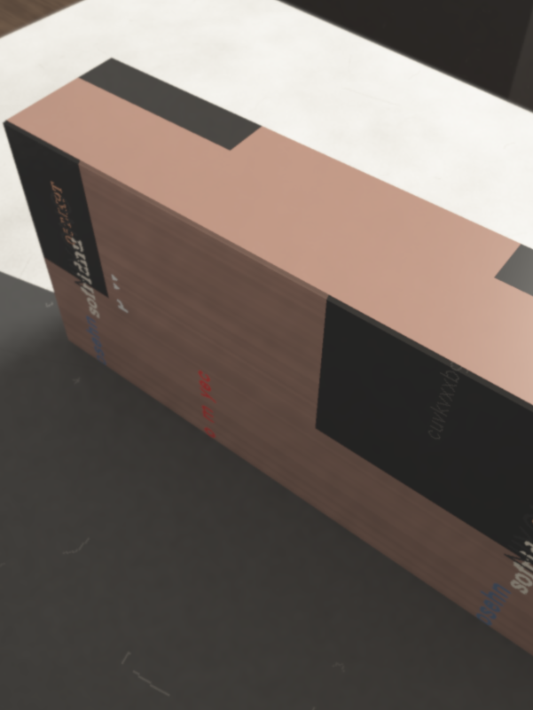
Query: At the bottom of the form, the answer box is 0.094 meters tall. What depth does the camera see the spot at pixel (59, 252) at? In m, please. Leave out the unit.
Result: 0.219
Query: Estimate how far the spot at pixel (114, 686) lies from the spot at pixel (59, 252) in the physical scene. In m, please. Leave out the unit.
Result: 0.116
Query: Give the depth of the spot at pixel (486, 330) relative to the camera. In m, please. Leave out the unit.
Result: 0.148
